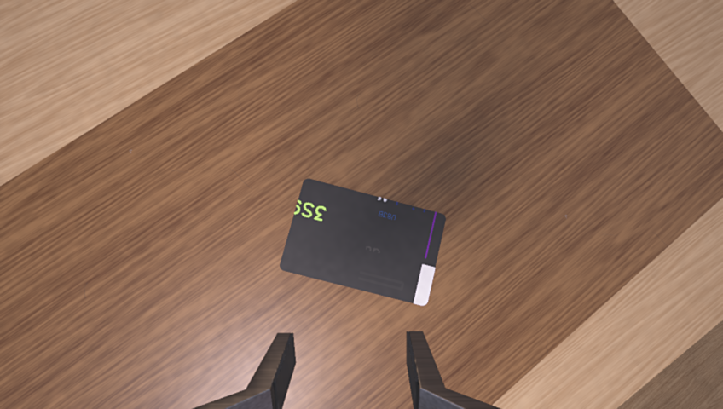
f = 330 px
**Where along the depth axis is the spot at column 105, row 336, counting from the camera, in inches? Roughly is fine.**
The camera sees the spot at column 105, row 336 at a depth of 7in.

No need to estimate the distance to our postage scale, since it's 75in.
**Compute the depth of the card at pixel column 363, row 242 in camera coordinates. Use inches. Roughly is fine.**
The distance from the camera to the card at pixel column 363, row 242 is 7in.

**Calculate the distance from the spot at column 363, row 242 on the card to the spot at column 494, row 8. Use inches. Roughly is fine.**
The vector from the spot at column 363, row 242 on the card to the spot at column 494, row 8 has a length of 7in.

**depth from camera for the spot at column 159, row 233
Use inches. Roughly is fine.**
Measured from the camera, the spot at column 159, row 233 is 7in away.

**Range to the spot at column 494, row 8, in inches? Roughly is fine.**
Along the camera's viewing axis, the spot at column 494, row 8 is 8in out.

